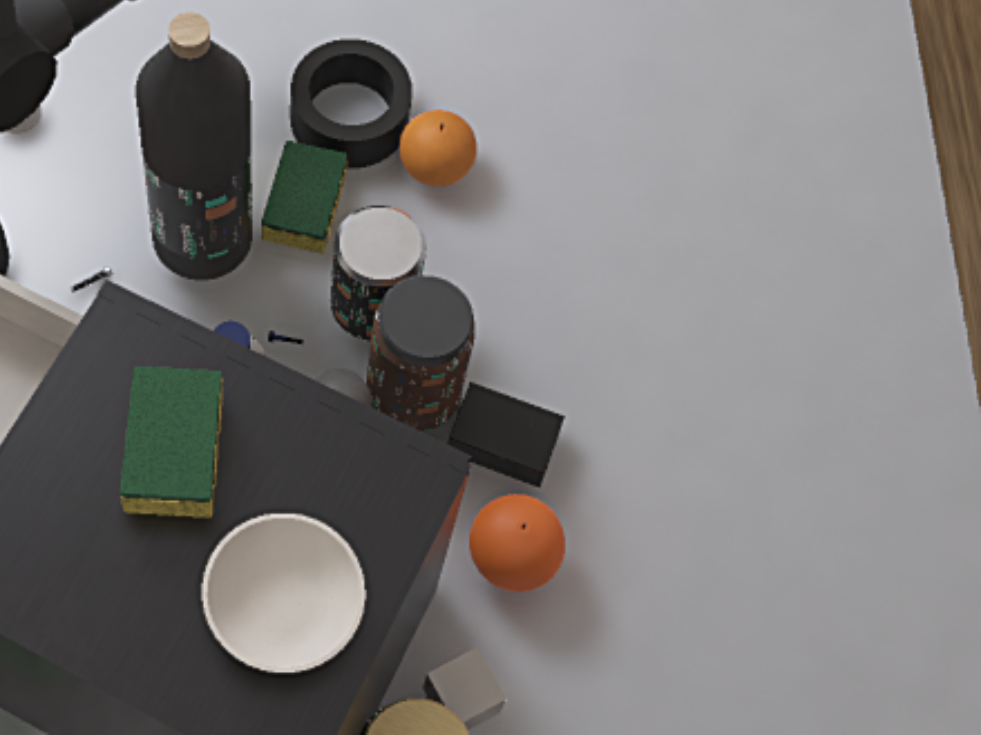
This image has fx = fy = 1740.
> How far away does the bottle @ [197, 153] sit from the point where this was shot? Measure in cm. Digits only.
132.3
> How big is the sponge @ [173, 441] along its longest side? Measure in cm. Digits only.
9.5
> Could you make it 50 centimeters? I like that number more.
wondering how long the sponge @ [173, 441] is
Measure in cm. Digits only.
9.5
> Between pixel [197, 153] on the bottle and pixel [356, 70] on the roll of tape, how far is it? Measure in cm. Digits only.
30.8
